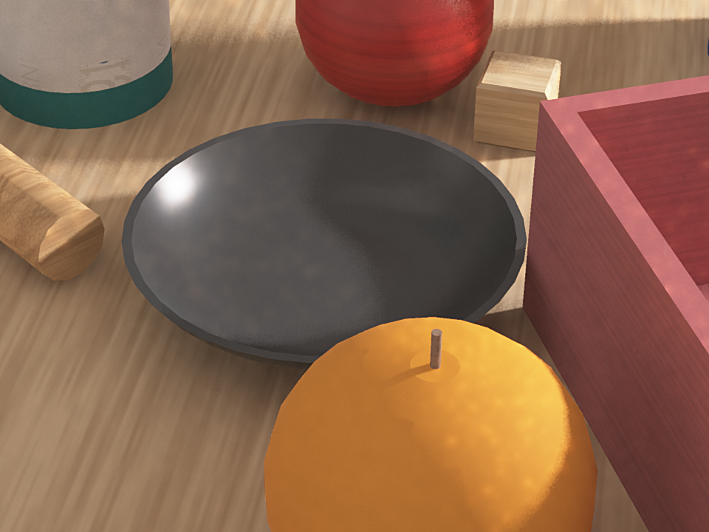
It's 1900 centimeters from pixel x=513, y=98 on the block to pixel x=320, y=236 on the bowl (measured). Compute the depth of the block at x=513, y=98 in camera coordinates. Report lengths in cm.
~61.3 centimeters
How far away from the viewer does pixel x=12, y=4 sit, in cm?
~60.8 centimeters
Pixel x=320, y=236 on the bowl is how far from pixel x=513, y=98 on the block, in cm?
Roughly 8.6 centimeters. The 1900 centimeters figure must have the wrong number or unit.
